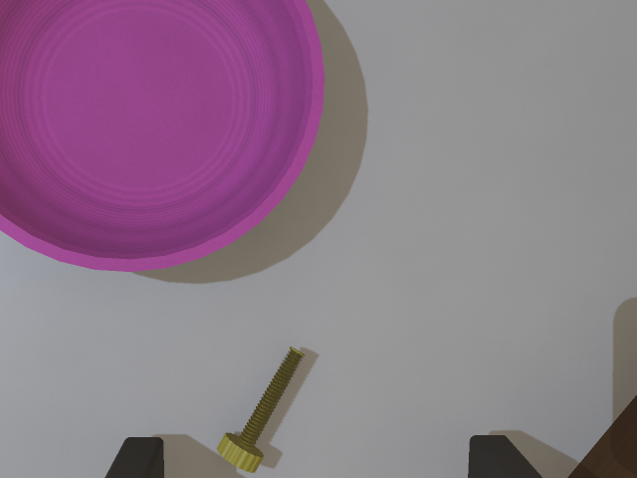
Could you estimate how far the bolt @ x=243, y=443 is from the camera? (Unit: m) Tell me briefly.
The bolt @ x=243, y=443 has a depth from the camera of 0.152 meters.
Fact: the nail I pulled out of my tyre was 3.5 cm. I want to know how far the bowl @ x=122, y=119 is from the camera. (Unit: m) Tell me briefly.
The z-distance from the camera to the bowl @ x=122, y=119 is 0.157 meters.
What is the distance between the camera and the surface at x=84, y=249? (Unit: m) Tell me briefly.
The distance between the lens and the surface at x=84, y=249 is 0.137 meters.
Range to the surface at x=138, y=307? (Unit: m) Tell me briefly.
Along the camera's viewing axis, the surface at x=138, y=307 is 0.158 meters out.
